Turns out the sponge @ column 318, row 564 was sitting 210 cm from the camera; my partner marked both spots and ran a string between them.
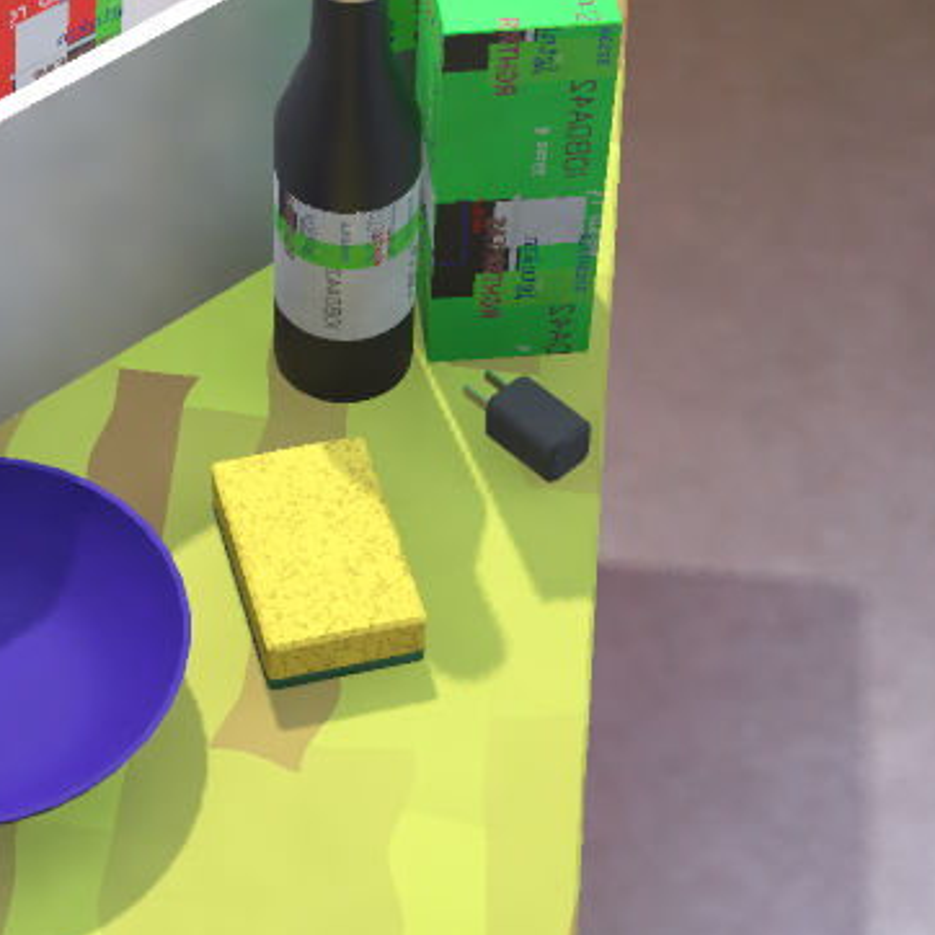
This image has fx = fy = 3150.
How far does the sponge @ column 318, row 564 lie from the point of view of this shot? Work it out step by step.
Depth: about 210.0 cm (from the question)
There's nothing to calculate: the depth is 210.0 cm.
